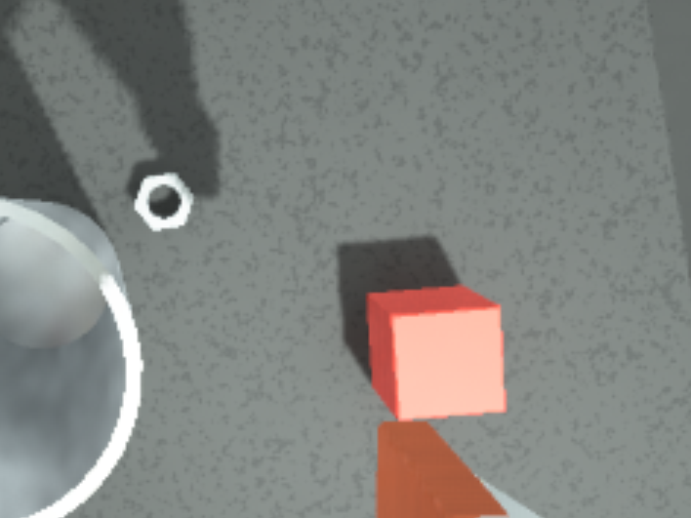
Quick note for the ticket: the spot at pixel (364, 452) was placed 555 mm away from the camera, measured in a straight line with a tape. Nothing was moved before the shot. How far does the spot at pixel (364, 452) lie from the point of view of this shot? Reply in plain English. The stated value is 555 mm.
